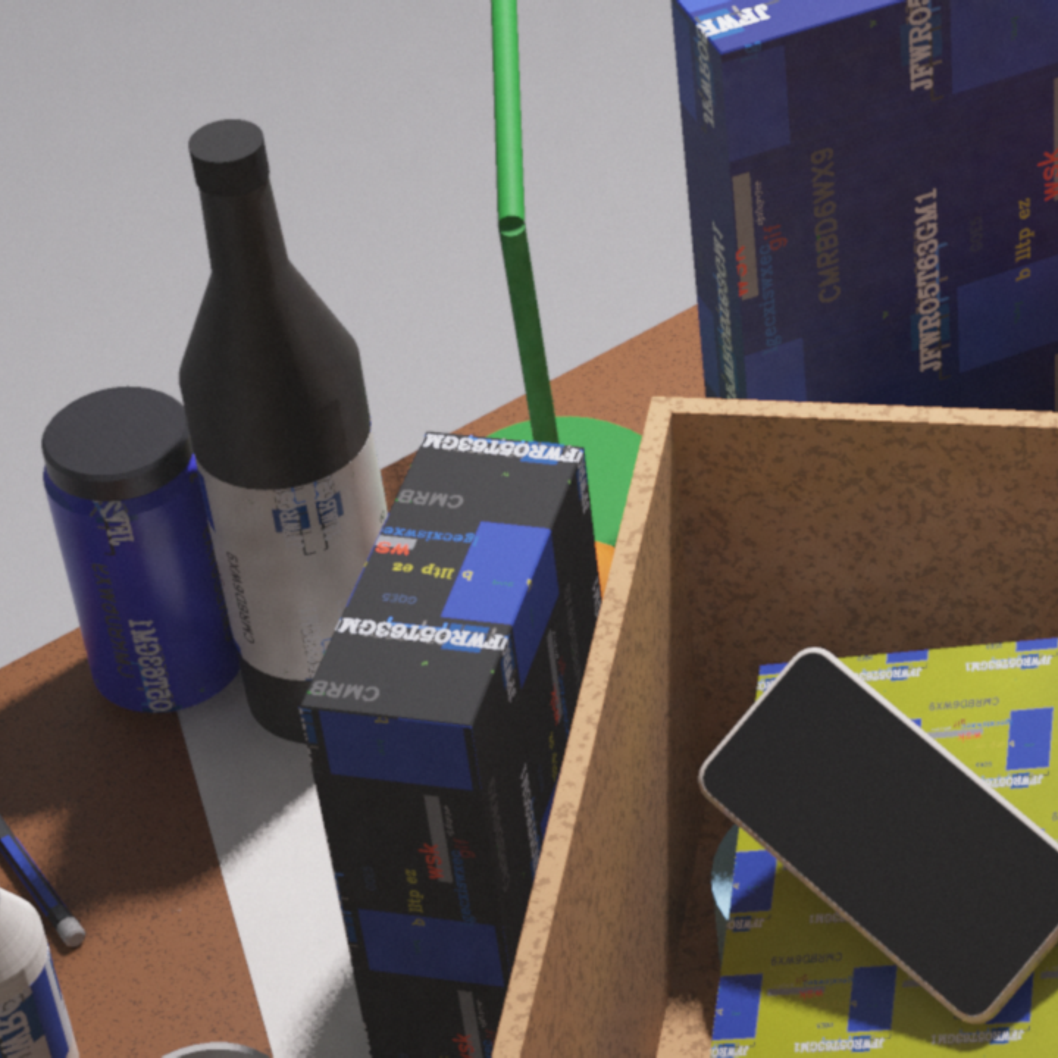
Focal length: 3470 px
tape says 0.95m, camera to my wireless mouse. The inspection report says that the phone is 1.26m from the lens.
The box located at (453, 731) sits 1.24m from the camera.
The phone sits 1.26m from the camera.
